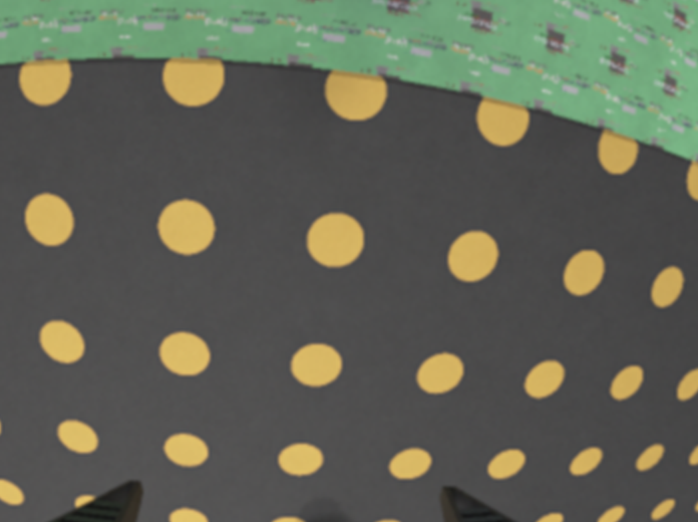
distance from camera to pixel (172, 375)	8.2 inches
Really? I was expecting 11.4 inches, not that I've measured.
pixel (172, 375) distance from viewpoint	8.2 inches
